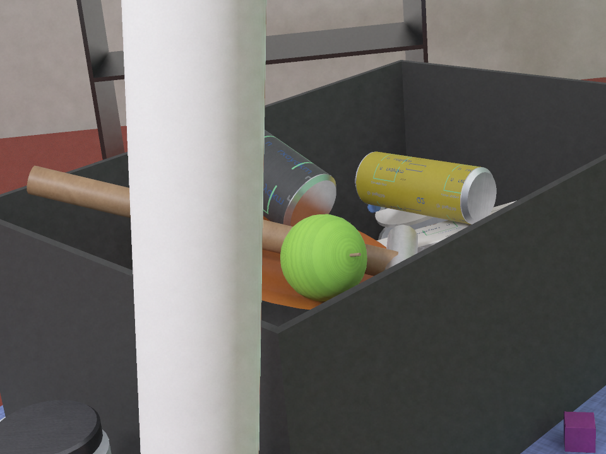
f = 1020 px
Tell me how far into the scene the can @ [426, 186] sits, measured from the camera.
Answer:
About 94.5 cm.
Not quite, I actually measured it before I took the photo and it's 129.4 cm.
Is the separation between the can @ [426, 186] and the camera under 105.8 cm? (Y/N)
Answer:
N.
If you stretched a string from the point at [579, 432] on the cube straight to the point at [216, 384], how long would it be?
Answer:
About 59.9 cm.
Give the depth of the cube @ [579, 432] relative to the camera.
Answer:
About 115.4 cm.
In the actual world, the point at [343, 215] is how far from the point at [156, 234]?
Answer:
About 105.5 cm.
